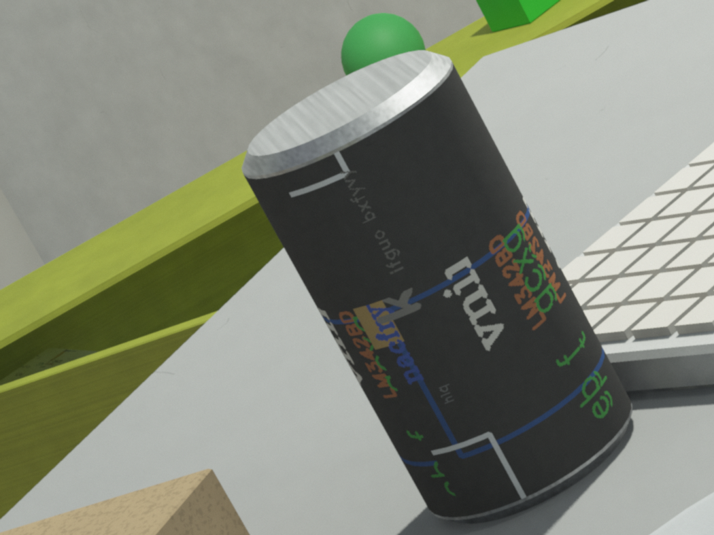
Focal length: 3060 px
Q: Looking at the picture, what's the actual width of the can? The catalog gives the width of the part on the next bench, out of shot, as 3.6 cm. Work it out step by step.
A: Depth: about 85.7 cm
Edges: (338, 345), (543, 236)
Size in pixels = sqrt((543 - 338)^2 + (345 - 236)^2) = 232 px
Real size = depth * size in pixels / focal length = 85.7 * 232 / 3060 = 6.5 cm
